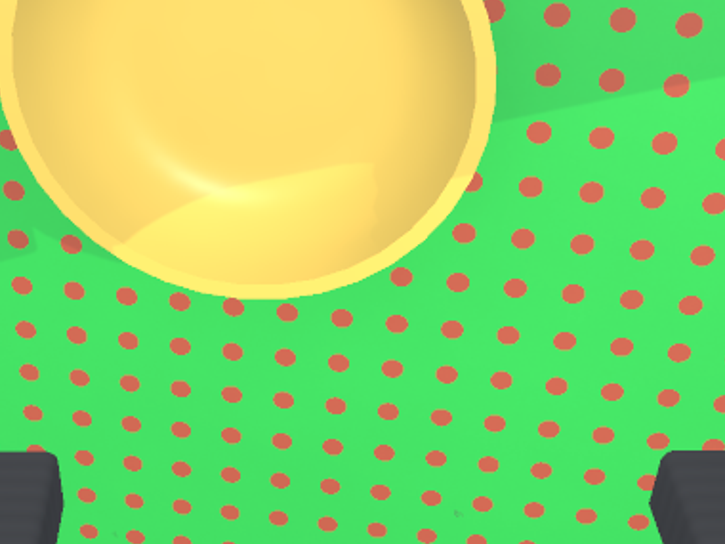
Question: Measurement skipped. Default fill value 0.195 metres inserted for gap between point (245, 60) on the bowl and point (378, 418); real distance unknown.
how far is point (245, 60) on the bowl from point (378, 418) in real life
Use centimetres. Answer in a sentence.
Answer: The vector from point (245, 60) on the bowl to point (378, 418) has a length of 8.2 centimetres.

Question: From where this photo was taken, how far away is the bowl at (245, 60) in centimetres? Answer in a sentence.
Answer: Along the camera's viewing axis, the bowl at (245, 60) is 19.5 centimetres out.

